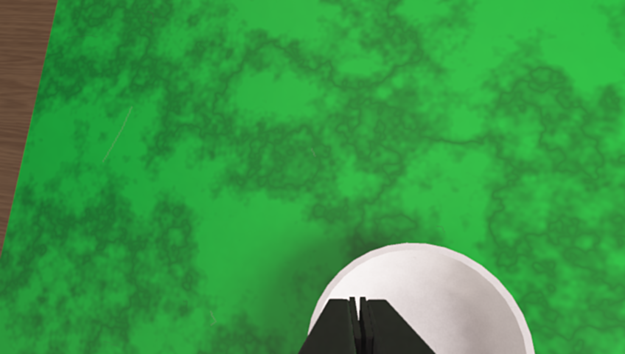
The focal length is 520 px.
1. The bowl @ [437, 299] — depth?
Approx. 24.2 cm
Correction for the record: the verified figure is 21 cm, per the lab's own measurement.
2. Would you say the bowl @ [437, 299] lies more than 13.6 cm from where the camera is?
Yes
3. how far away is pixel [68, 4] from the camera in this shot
Approx. 29.5 cm
